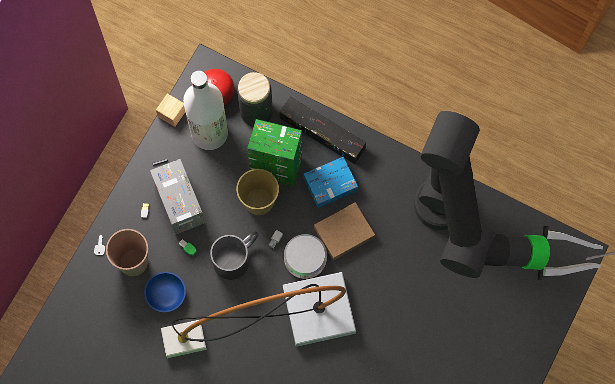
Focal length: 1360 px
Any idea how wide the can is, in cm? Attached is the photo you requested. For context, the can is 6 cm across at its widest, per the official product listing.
6 cm.
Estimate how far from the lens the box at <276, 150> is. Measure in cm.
187 cm.
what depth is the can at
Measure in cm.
193 cm.
